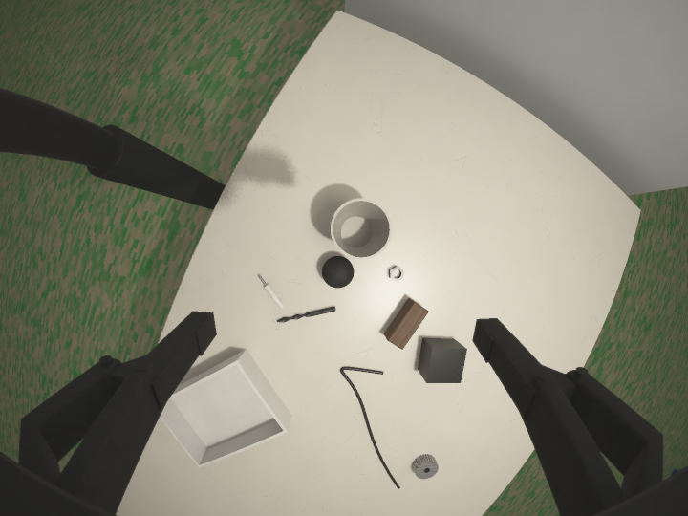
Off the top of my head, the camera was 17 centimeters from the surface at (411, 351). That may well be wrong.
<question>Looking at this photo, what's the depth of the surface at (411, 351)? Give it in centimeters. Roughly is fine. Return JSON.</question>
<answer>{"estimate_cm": 47}</answer>
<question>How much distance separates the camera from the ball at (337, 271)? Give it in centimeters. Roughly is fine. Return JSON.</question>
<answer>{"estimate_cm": 42}</answer>
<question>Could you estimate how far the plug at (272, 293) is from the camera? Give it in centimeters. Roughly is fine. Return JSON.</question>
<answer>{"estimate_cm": 45}</answer>
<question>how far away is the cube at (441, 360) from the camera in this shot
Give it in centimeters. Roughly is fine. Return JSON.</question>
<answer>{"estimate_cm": 42}</answer>
